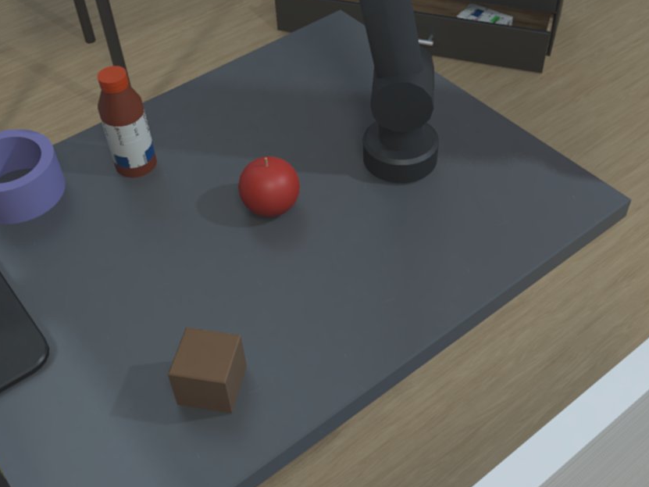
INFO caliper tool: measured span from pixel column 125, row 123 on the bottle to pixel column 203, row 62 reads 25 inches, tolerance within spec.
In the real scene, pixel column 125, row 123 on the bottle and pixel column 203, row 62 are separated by 25 inches, point to point.
